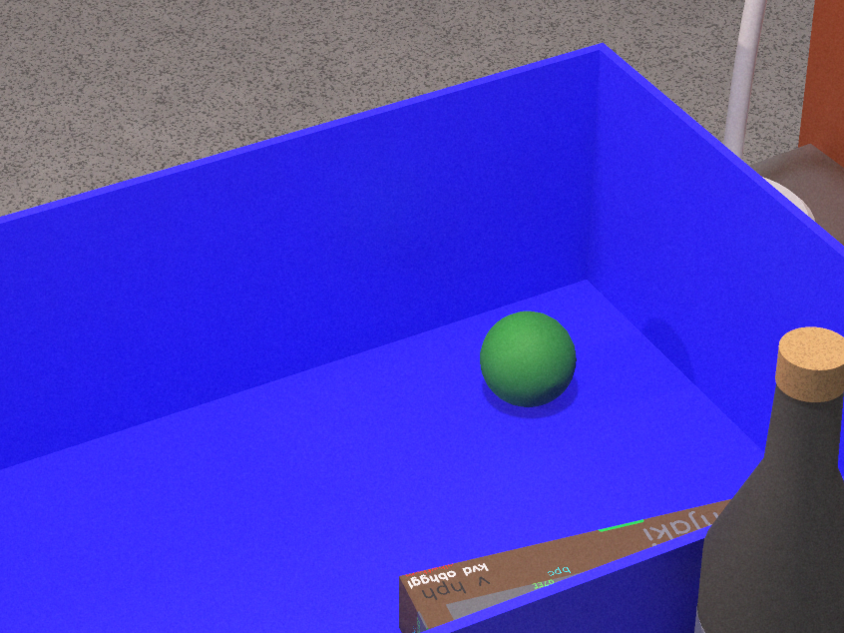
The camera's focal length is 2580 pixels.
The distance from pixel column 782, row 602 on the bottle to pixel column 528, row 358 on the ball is 0.396m.
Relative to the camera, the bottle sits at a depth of 1.123m.
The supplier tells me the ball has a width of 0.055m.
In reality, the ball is 0.055m wide.
